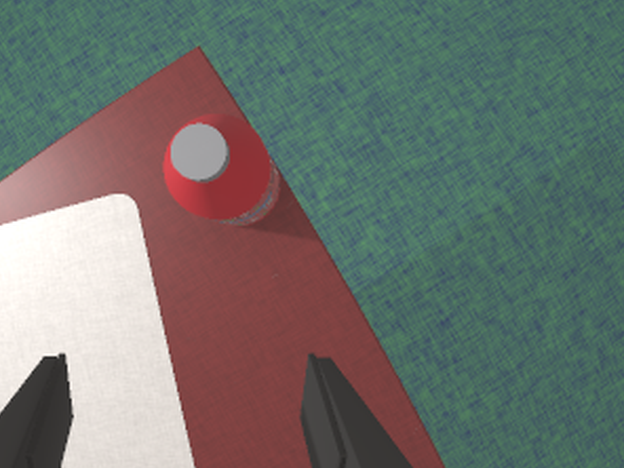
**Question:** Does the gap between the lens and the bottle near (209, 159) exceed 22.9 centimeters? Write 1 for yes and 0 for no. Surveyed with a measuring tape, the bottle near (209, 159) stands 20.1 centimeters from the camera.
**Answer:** 0

